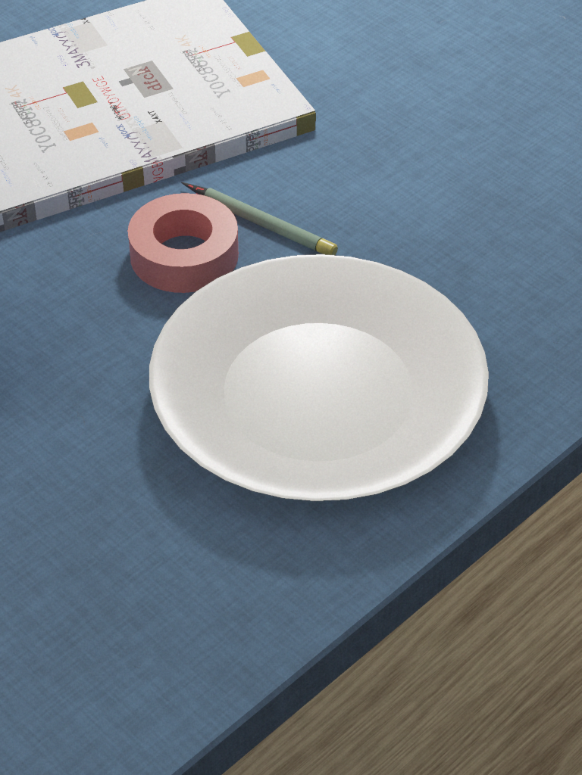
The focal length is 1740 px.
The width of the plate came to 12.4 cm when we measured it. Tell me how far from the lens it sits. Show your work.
True size ≈ 12.4 cm (given)
Endpoints: (149, 384), (487, 371)
Apparent size = sqrt((487 - 149)^2 + (384 - 371)^2) = 338 px
Depth = focal length * true size / apparent size = 1740 * 12.4 / 338 = 63.8 cm
